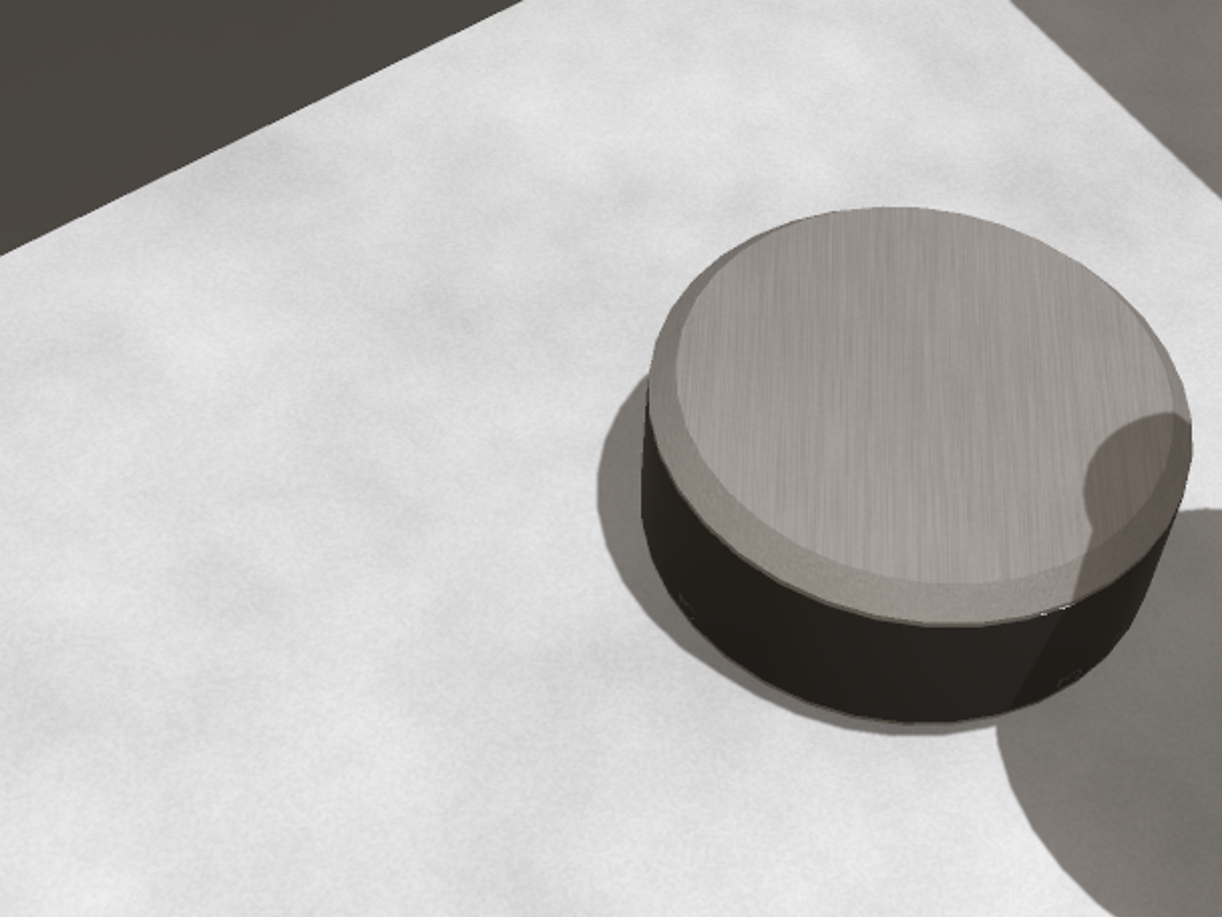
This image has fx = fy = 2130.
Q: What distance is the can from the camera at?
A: Roughly 0.316m.
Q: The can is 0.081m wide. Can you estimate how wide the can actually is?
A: The stated value is 0.081m.
